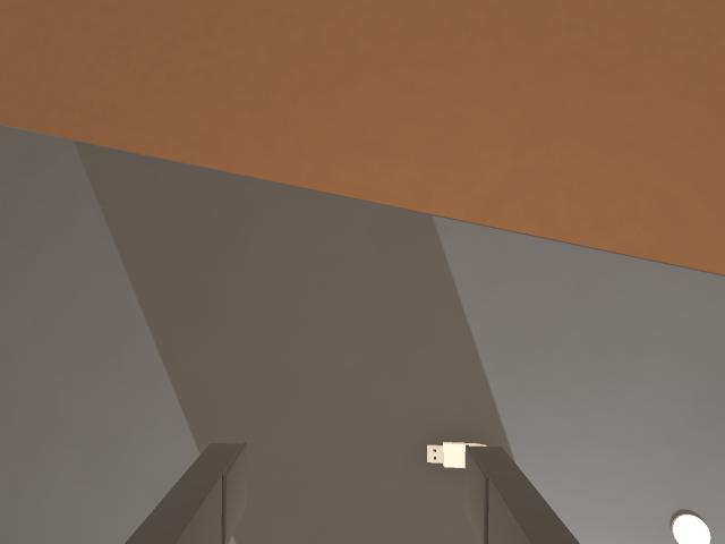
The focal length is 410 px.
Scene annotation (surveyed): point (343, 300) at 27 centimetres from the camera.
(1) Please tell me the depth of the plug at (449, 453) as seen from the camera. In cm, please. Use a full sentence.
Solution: Along the camera's viewing axis, the plug at (449, 453) is 22.8 centimetres out.
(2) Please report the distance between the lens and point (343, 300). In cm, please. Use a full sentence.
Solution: The z-distance from the camera to point (343, 300) is 27 centimetres.
